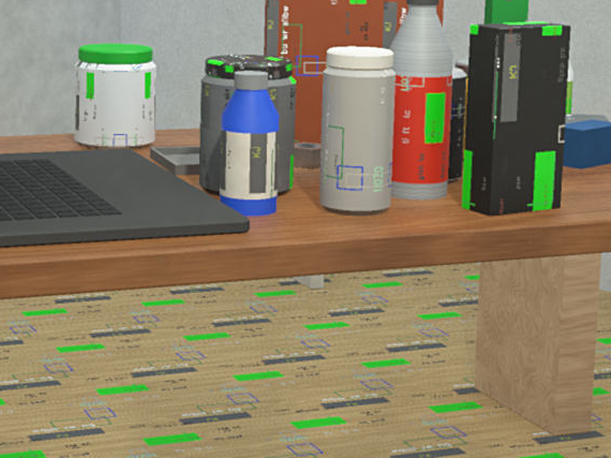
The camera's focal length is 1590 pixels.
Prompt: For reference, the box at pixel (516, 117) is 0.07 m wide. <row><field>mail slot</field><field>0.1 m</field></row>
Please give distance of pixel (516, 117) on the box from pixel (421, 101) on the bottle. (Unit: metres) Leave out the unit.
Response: 0.07

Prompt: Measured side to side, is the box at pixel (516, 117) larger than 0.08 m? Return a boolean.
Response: false

